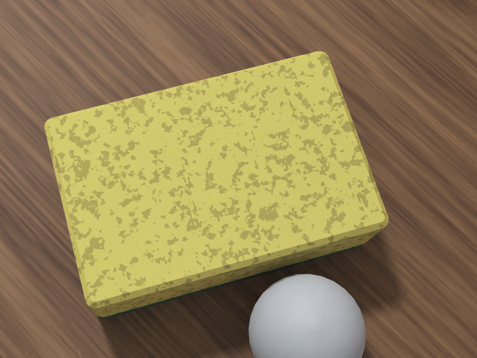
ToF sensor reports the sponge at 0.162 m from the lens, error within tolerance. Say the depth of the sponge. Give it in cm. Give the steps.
Depth ≈ 16.2 cm (your figure)
Answer: 16.2 cm
